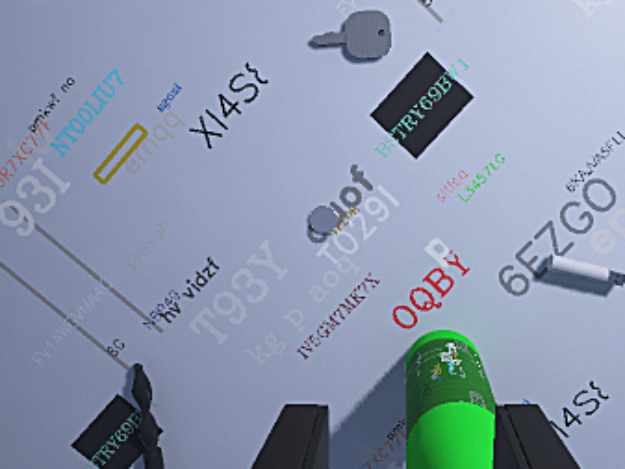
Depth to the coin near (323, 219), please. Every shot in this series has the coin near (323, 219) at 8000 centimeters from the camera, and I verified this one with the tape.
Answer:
That 8000 centimeters doesn't fit this picture. I'd estimate 33.8 centimeters.
